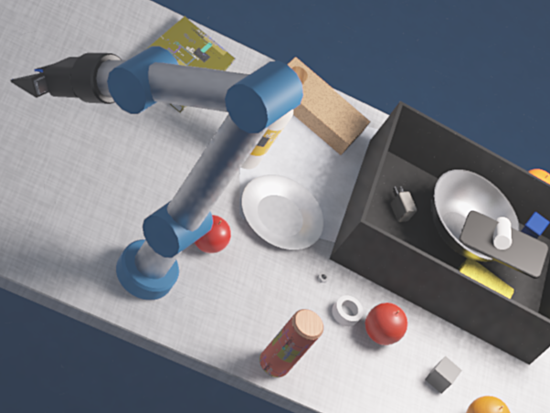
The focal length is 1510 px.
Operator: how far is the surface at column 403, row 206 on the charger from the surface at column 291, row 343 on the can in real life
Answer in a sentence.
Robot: Measured point to point, the surface at column 291, row 343 on the can and the surface at column 403, row 206 on the charger are 1.5 ft apart.
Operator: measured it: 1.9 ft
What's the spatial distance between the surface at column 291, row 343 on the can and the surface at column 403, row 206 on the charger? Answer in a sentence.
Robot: The straight-line distance between the surface at column 291, row 343 on the can and the surface at column 403, row 206 on the charger is 1.9 ft.
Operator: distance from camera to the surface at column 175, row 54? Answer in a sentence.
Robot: The z-distance from the camera to the surface at column 175, row 54 is 11.1 ft.
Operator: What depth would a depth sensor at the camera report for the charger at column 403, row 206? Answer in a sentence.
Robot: The z-distance from the camera to the charger at column 403, row 206 is 11.1 ft.
